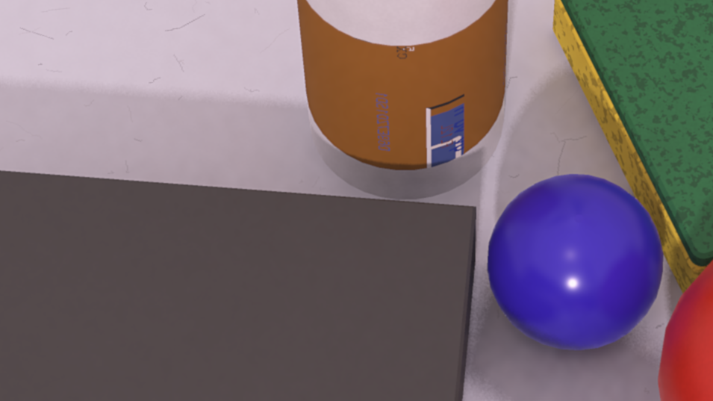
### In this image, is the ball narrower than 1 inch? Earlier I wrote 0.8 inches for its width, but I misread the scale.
No

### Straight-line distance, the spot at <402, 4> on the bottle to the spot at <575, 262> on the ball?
2.9 inches

